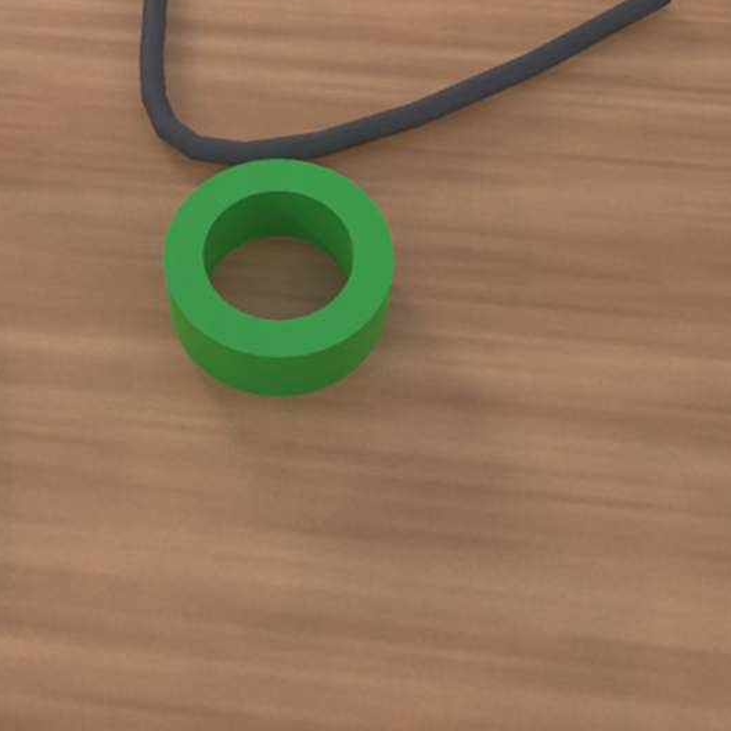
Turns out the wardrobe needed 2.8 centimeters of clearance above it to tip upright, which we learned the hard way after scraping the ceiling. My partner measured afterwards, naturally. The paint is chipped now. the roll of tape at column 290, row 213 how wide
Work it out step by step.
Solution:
Depth ≈ 27.3 cm
Endpoints: (165, 278), (391, 278)
Size in pixels = 391 - 165 = 226 px
Focal length ≈ 1300 px
Actual size = depth · size in pixels / focal length = 27.3 · 226 / 1300 = 4.7 cm
